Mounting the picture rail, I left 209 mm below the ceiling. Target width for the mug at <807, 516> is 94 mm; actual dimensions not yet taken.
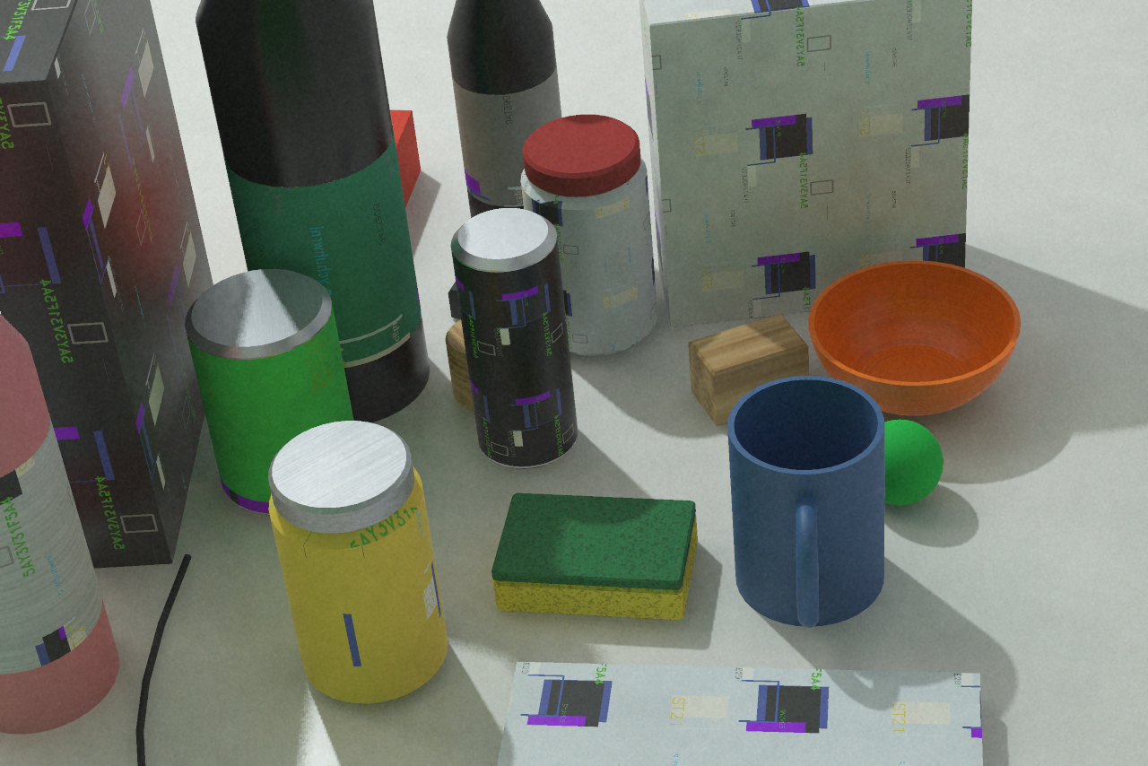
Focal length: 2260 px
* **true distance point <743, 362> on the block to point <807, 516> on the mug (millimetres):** 183
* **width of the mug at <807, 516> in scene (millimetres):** 70
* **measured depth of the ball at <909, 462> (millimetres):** 1109
